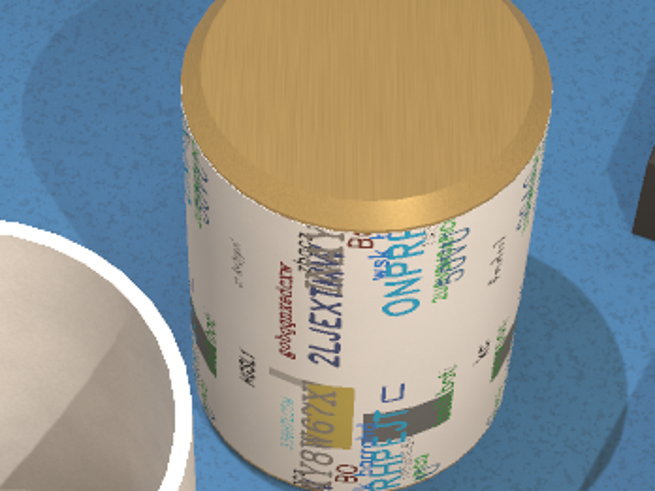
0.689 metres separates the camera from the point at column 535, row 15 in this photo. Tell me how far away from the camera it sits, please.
0.689 metres
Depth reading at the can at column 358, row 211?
0.49 metres
